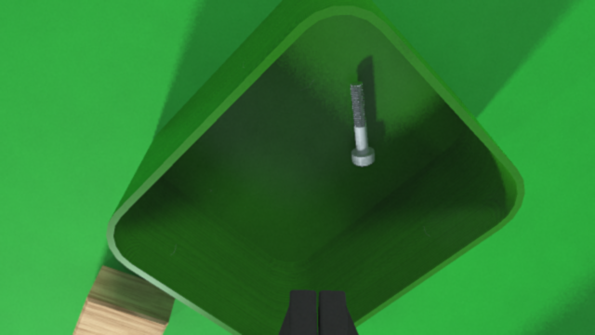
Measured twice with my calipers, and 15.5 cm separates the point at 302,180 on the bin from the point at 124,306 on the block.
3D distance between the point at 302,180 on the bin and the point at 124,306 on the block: 15.5 cm
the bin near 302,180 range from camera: 32.5 cm
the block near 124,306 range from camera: 34.1 cm
